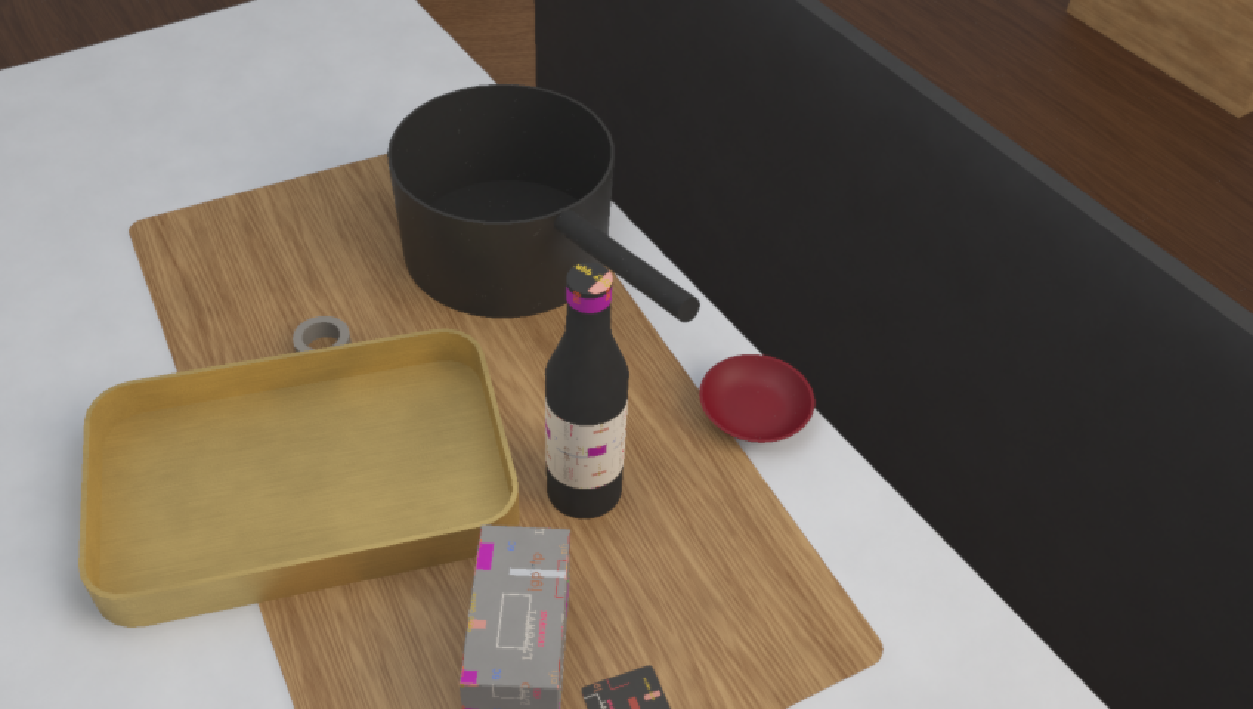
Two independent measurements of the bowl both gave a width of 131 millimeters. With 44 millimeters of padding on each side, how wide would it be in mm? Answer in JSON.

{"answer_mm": 219}

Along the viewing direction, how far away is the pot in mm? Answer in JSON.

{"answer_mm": 1632}

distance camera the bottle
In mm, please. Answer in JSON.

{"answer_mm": 1118}

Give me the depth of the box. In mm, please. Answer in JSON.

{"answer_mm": 1056}

